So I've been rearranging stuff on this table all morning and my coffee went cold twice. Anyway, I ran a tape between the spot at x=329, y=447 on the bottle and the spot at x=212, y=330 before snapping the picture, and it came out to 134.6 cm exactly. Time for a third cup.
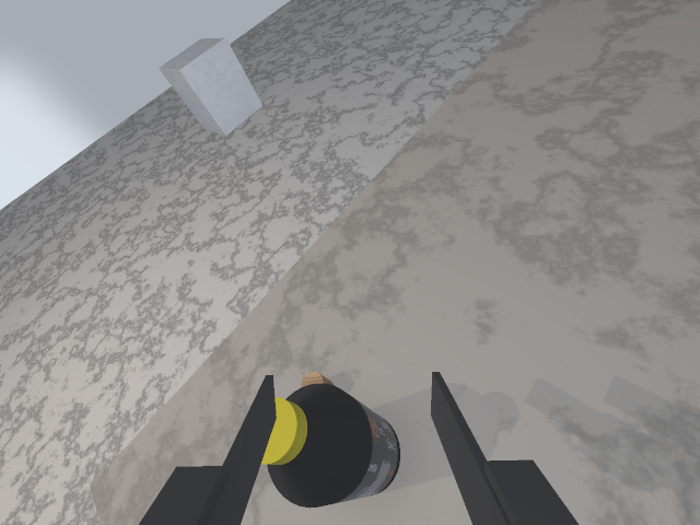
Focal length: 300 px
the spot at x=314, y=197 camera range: 166.4 cm
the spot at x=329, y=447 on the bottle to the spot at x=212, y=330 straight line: 134.6 cm
